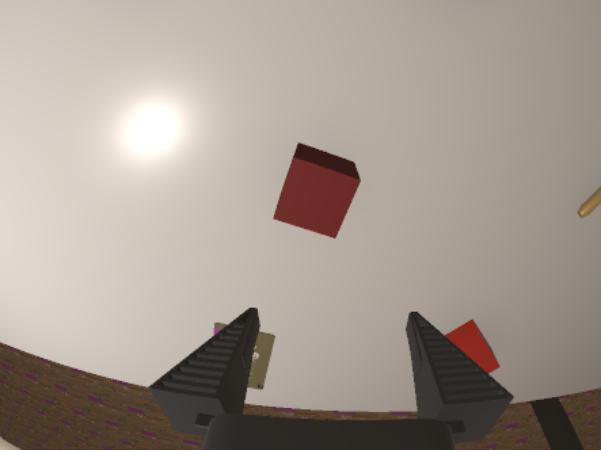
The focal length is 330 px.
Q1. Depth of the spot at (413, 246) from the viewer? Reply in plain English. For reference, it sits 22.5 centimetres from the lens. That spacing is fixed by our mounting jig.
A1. The camera sees the spot at (413, 246) at a depth of 22.5 centimetres.

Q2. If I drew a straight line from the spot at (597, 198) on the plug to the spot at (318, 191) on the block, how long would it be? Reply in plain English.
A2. Straight-line distance, the spot at (597, 198) on the plug to the spot at (318, 191) on the block: 22.5 centimetres.

